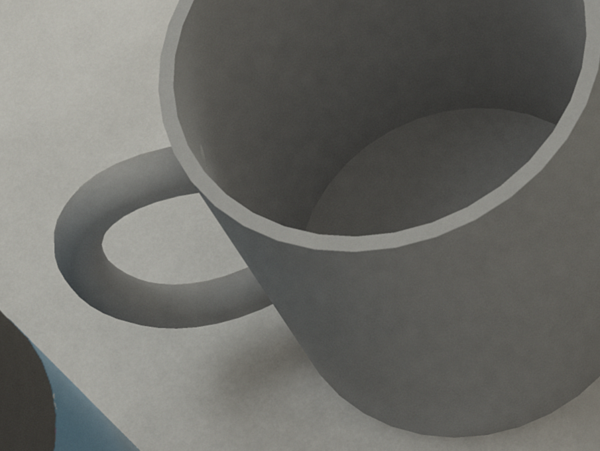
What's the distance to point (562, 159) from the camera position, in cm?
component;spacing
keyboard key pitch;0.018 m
32.4 centimeters.

